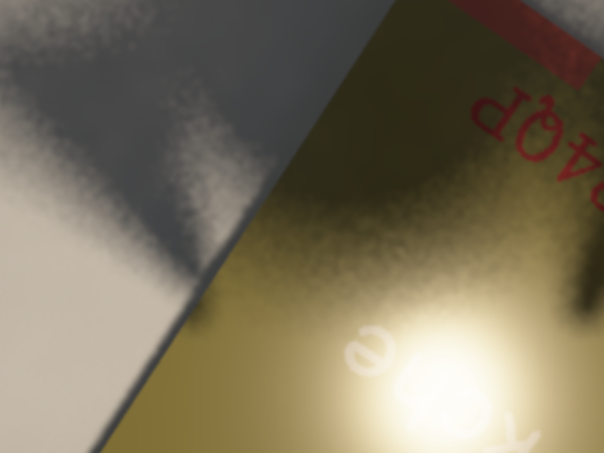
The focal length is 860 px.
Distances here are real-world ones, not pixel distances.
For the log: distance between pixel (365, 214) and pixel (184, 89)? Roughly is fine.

5 centimetres

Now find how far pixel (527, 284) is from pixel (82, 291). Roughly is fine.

10 centimetres

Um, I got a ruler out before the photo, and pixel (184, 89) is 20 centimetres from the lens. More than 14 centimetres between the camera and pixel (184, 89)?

Yes

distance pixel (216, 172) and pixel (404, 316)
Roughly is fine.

5 centimetres

